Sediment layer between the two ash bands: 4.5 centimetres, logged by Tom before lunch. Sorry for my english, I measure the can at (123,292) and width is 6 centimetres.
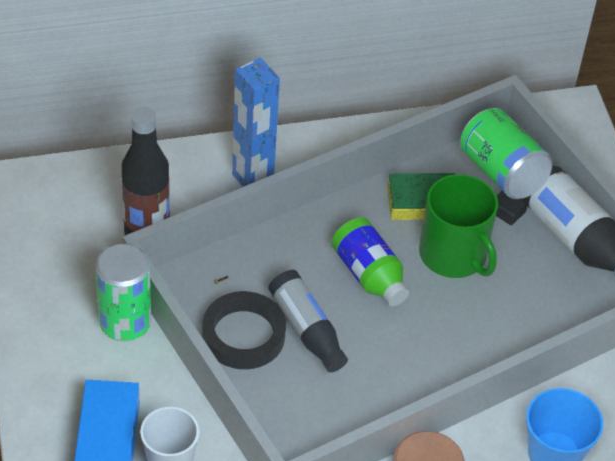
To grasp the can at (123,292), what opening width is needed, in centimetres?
6 centimetres

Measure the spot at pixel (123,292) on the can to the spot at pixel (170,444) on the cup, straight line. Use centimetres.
18 centimetres

